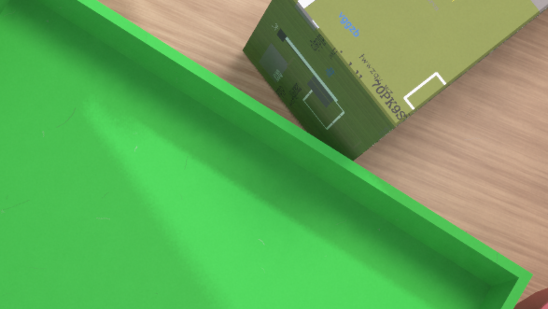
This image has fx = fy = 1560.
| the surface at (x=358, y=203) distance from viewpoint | 619 millimeters. |
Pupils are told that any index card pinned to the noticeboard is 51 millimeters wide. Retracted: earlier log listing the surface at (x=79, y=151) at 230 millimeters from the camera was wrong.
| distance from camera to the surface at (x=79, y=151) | 605 millimeters. |
